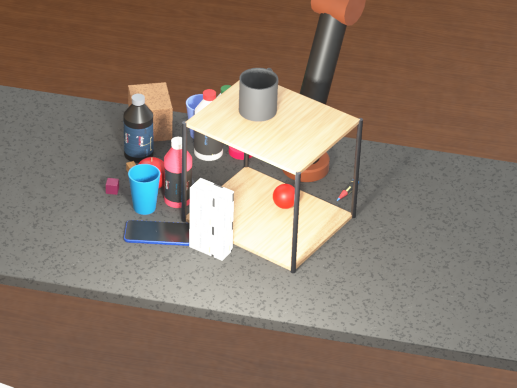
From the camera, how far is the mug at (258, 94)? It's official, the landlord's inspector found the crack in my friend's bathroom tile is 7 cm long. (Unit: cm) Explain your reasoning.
True span ≈ 12.0 cm
Endpoints: (257, 121), (259, 68)
Span in the image = √((259 - 257)² + (121 - 68)²) = 53 px
Focal length ≈ 1940 px
Depth = focal length × true span / span in the image = 1940 × 12.0 / 53 = 439.2 cm
